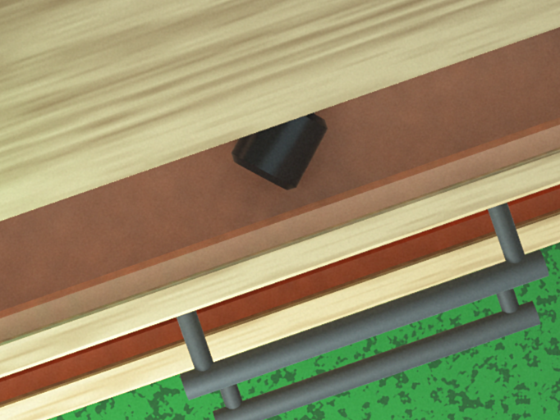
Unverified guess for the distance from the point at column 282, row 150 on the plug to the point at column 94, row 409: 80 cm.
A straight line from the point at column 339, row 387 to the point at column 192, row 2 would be 23.8 cm long.
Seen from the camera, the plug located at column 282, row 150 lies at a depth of 91.1 cm.
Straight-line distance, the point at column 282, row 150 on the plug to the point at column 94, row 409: 31.6 cm.
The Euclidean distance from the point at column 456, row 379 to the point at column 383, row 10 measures 38.8 cm.
